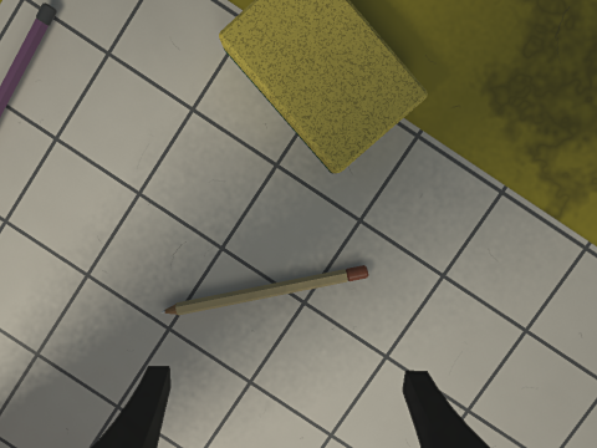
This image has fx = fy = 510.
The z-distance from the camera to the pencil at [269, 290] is 28.4 centimeters.
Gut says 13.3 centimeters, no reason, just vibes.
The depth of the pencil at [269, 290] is 28.4 centimeters.
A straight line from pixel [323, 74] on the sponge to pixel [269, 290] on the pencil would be 11.9 centimeters long.
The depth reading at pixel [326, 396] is 29.6 centimeters.
